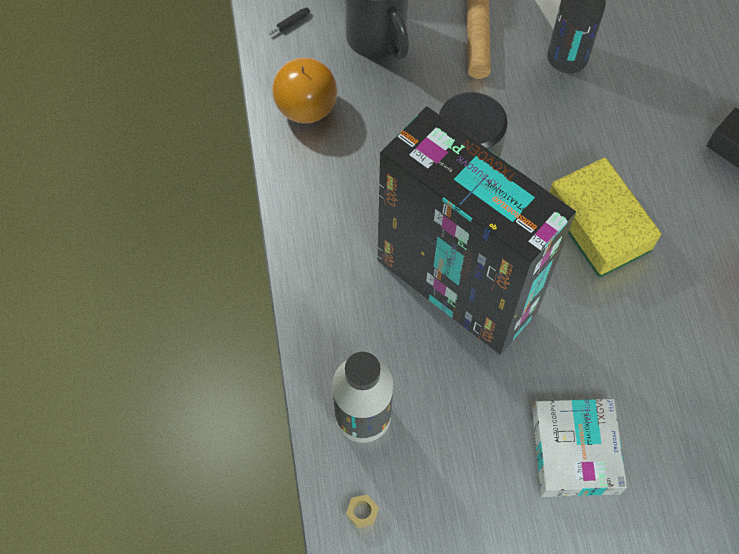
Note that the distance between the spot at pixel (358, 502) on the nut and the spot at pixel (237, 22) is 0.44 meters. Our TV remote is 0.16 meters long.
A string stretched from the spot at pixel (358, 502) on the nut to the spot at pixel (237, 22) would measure 0.44 meters.
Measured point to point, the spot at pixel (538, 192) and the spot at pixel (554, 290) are 0.166 meters apart.
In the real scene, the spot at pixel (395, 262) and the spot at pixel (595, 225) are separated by 0.156 meters, point to point.
